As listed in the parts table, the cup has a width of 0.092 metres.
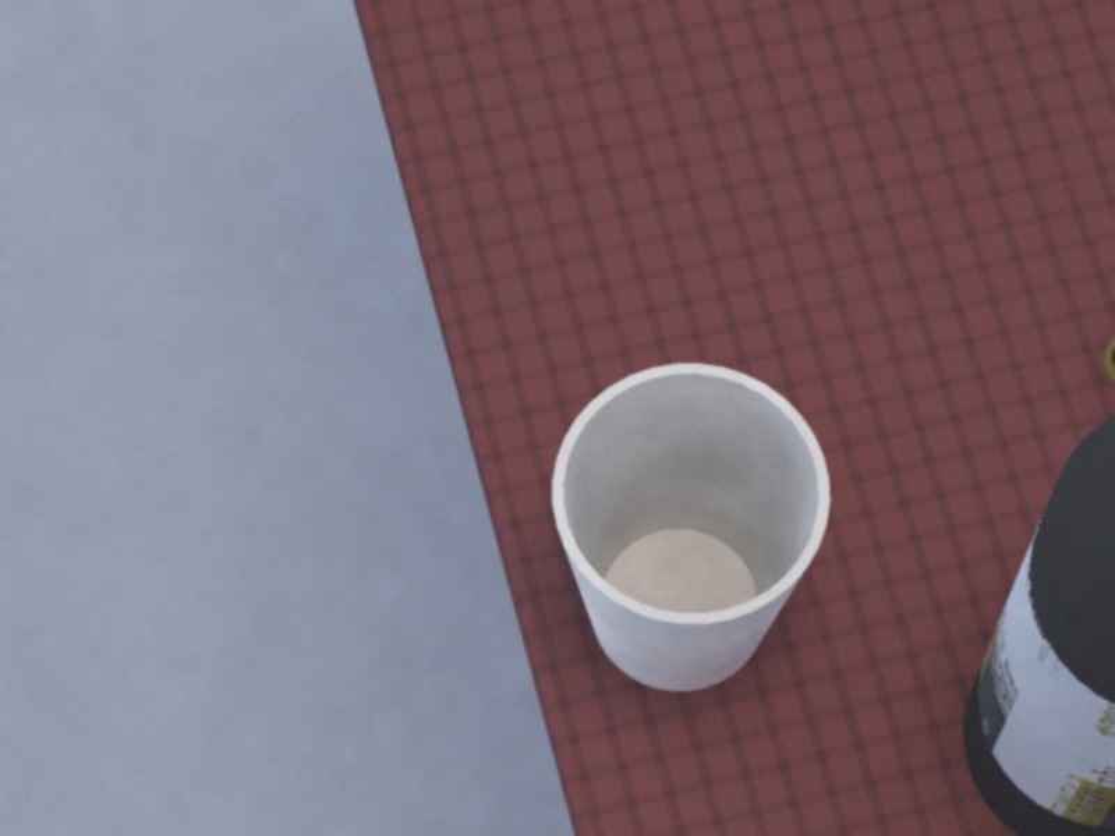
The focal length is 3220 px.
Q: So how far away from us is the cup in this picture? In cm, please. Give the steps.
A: Actual span = 9.2 cm, as given
Opposite edges: (571, 566), (827, 474)
Span in the image = √((827 - 571)² + (566 - 474)²) = 272 px
Distance = focal length × actual span / span in the image = 3220 × 9.2 / 272 = 108.9 cm
